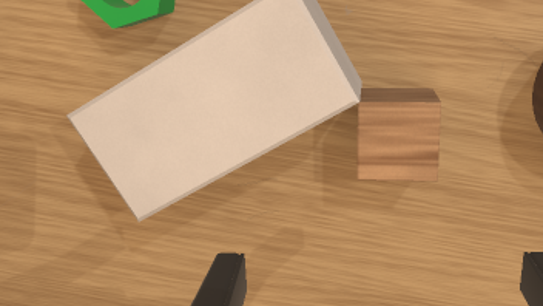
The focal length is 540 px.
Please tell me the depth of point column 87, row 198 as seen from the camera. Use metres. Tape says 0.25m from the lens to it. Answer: 0.25
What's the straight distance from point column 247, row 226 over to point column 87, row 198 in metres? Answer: 0.073
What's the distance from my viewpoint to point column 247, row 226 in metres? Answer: 0.24
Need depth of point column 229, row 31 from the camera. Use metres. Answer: 0.172
